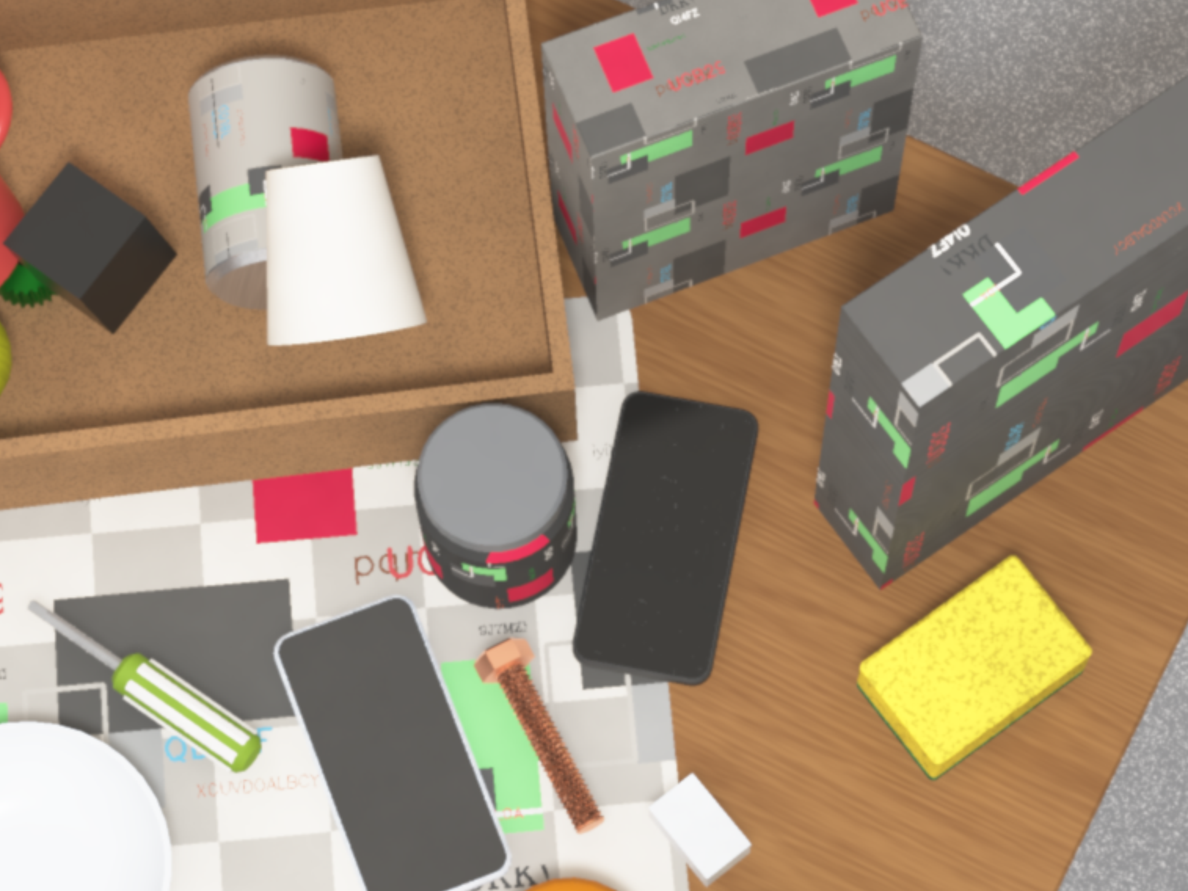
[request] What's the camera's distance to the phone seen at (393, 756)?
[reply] Close to 1.71 m.
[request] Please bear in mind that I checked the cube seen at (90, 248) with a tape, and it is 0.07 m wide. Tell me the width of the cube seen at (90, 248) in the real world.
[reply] Using the given value, 0.07 m.
